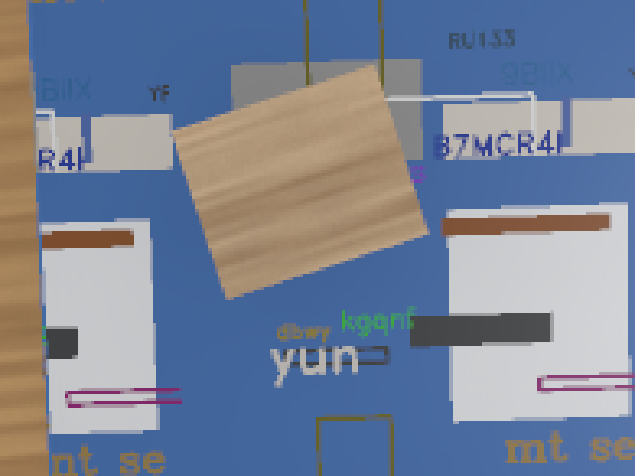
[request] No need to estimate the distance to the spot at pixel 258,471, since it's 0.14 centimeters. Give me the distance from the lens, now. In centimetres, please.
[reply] I think there's been a mix-up: it looks like 29.7 centimeters, not 0.14 centimeters.
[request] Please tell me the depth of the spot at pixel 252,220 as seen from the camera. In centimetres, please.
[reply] 24.3 centimeters.
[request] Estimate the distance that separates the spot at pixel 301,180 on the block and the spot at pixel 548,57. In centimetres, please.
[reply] 8.3 centimeters.
